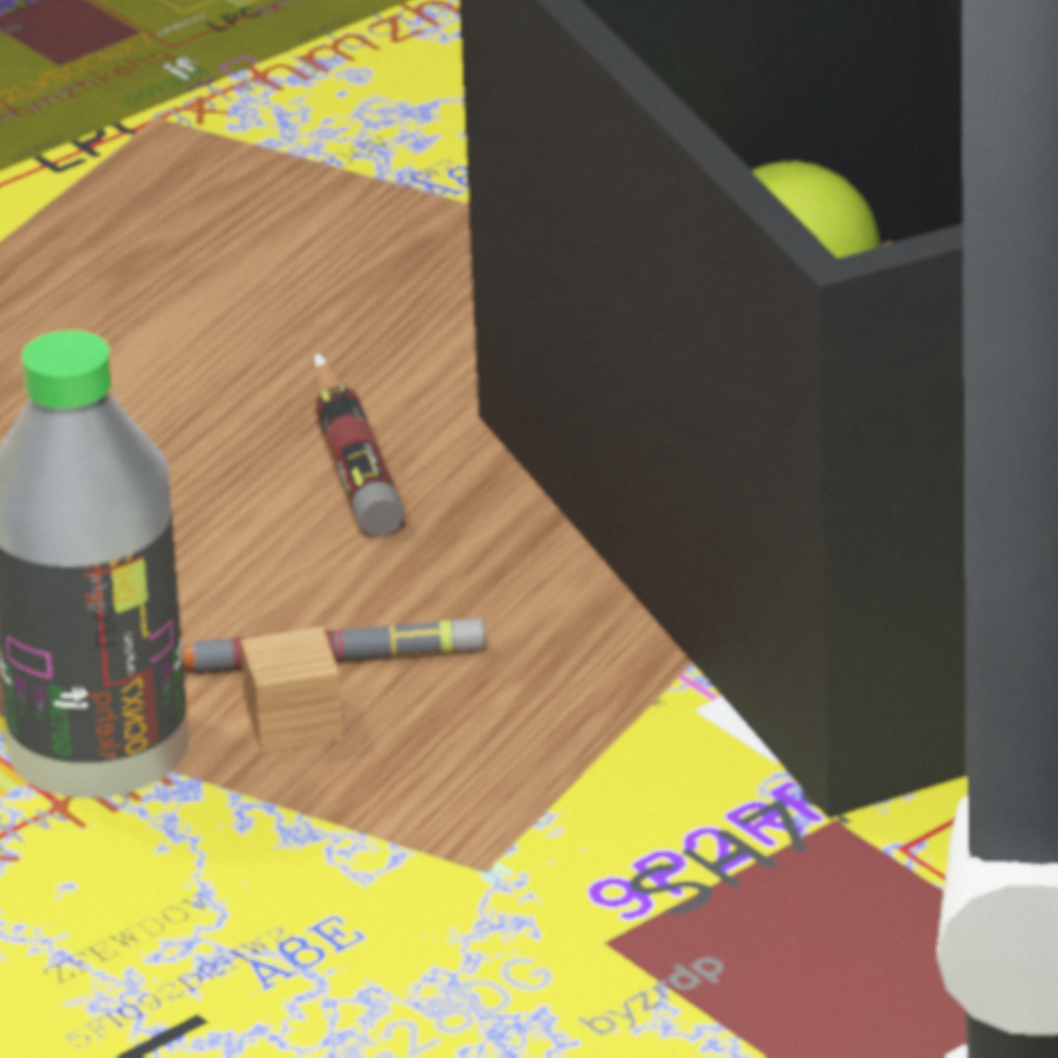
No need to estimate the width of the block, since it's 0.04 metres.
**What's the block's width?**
0.04 metres

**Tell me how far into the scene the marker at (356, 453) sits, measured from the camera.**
About 3.06 metres

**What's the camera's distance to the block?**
About 2.88 metres

